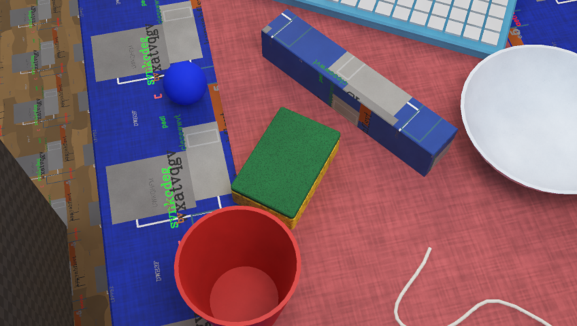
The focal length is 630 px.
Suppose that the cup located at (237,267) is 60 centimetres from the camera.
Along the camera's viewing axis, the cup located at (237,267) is 60 centimetres out.
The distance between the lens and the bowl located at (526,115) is 69 centimetres.
